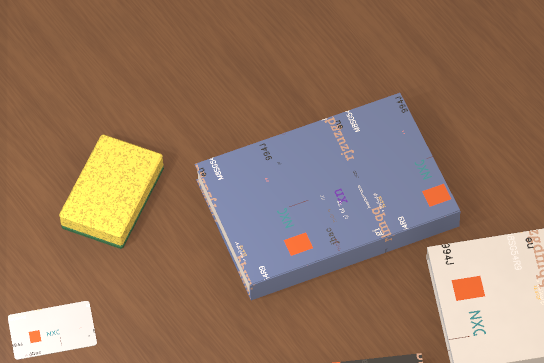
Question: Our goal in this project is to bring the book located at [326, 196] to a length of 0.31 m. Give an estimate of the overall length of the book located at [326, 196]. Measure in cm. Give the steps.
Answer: Distance ≈ 273.6 cm
Edges: (221, 232), (432, 157)
Size in the image = √((432 - 221)² + (232 - 157)²) = 224 px
Focal length ≈ 2620 px
Physical size = distance × size in the image / focal length = 273.6 × 224 / 2620 = 23.4 cm
